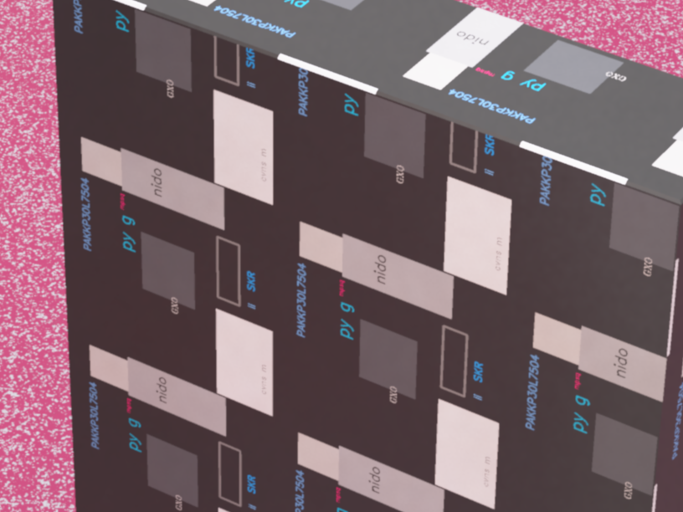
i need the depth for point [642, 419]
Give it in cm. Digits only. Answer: 88
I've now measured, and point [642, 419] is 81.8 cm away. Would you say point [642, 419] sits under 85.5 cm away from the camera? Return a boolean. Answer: true
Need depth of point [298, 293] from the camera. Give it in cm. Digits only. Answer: 86.6
